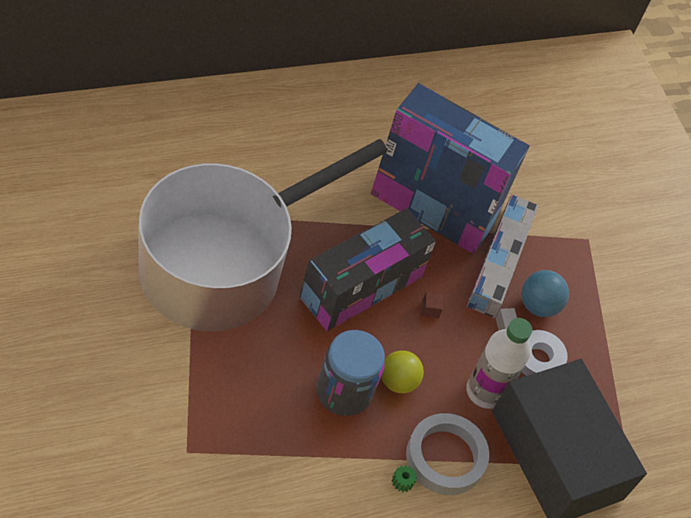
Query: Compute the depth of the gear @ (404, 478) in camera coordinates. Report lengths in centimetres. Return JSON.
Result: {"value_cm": 161}
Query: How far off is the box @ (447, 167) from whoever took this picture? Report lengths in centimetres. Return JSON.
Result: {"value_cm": 172}
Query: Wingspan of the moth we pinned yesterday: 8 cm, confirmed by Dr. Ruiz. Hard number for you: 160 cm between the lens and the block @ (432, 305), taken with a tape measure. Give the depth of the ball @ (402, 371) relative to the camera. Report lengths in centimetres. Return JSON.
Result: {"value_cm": 151}
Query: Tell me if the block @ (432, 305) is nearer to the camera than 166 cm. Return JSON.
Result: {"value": true}
